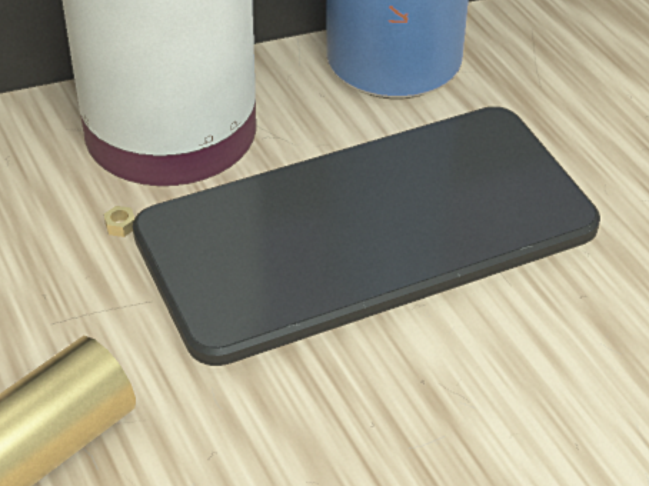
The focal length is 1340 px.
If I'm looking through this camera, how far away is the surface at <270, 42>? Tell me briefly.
The surface at <270, 42> sits about 53.5 centimeters away.
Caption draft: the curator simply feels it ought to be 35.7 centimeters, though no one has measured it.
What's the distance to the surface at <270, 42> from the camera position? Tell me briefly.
Its depth is about 53.5 centimeters.
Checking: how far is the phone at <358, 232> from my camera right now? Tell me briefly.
It's 44.8 centimeters away.
